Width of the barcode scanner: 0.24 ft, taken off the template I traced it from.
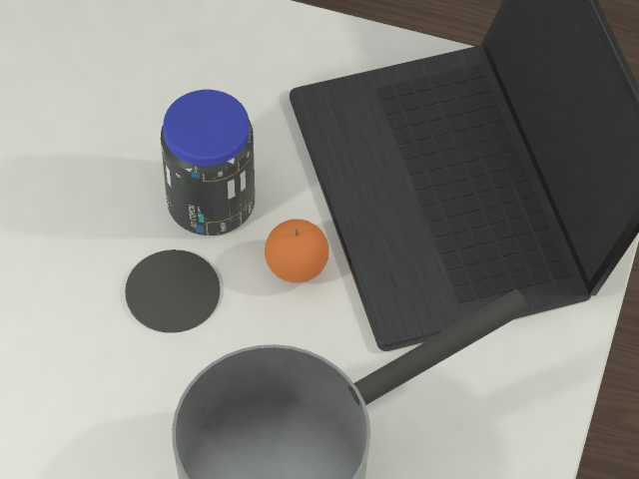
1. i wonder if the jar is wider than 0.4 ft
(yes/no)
no
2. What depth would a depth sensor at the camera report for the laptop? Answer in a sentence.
It's 6.3 ft away.
